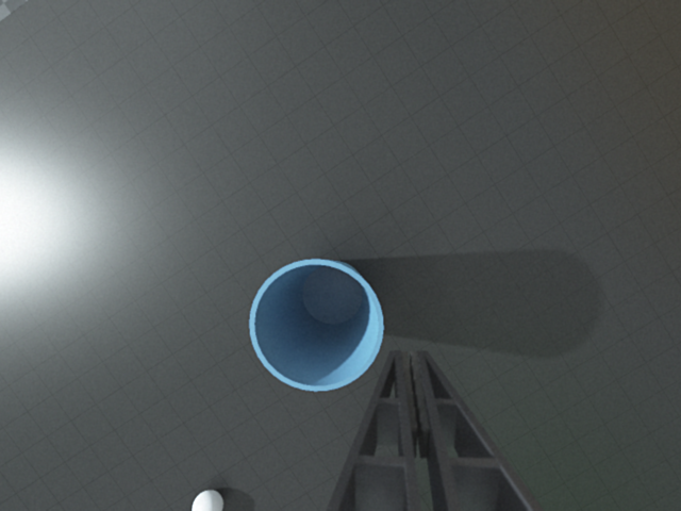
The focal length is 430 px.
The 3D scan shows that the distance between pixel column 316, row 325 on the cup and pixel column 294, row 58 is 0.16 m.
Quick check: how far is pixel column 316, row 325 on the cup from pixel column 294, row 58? 0.16 m.
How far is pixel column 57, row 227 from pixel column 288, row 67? 0.175 m.
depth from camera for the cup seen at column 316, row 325 0.26 m.
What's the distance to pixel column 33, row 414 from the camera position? 0.292 m.
